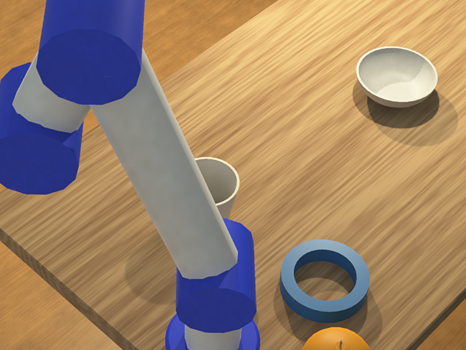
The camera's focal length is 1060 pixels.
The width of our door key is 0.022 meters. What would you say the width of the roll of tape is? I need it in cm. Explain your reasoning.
Depth ≈ 126.8 cm
Opposite edges: (280, 271), (367, 290)
Apparent span = sqrt((367 - 280)^2 + (290 - 271)^2) = 89 px
Physical span = depth * apparent span / focal length = 126.8 * 89 / 1060 = 10.6 cm
